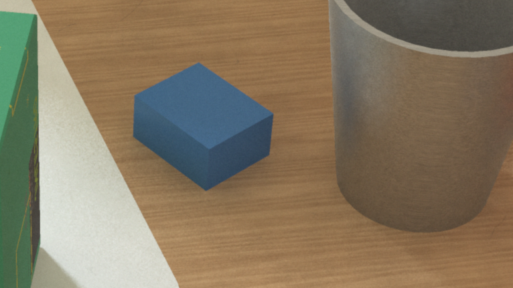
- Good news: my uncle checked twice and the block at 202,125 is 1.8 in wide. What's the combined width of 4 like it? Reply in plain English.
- It works out to 7.2 in.
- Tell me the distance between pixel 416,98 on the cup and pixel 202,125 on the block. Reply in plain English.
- The segment joining pixel 416,98 on the cup and pixel 202,125 on the block has a length of 3.4 in.
